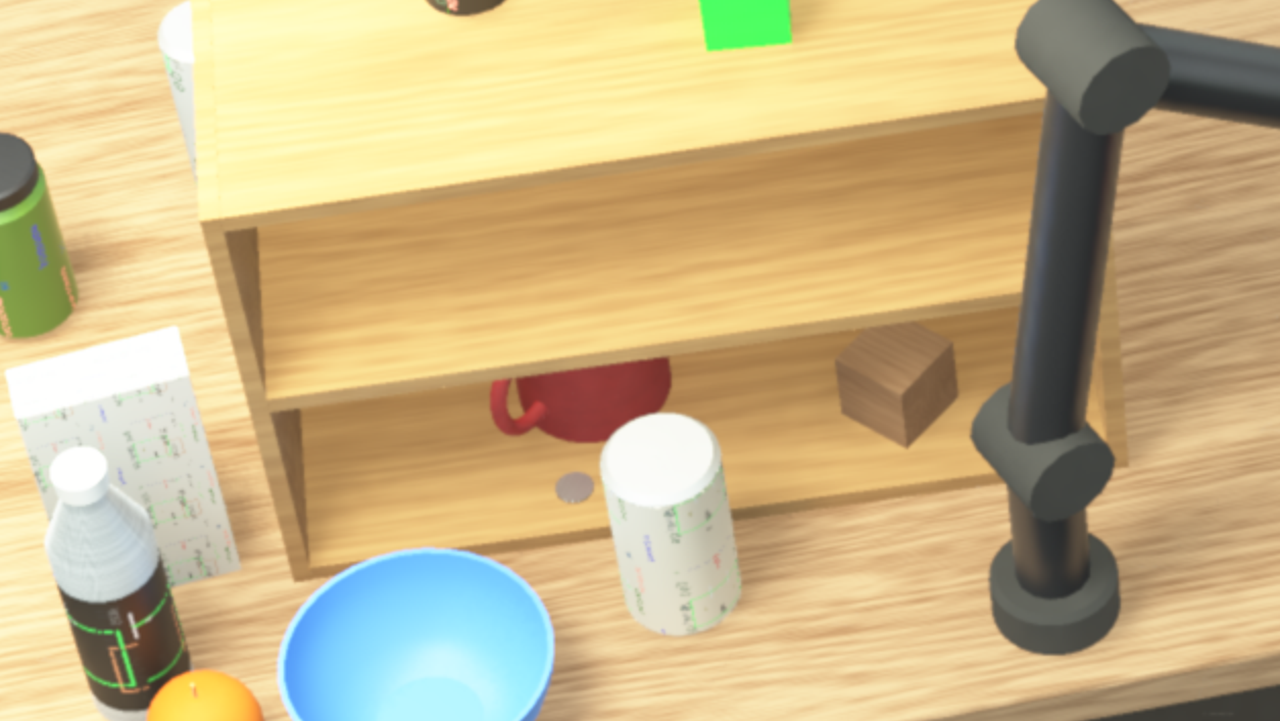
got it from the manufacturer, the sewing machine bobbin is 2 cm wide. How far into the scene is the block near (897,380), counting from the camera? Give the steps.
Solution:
Physical size ~ 6.9 cm
Edges: (845, 349), (949, 406)
Size in the image = sqrt((949 - 845)**2 + (406 - 349)**2) = 119 px
Focal length ~ 5260 px
Distance = focal length * physical size / size in the image = 5260 * 6.9 / 119 = 305.0 cm
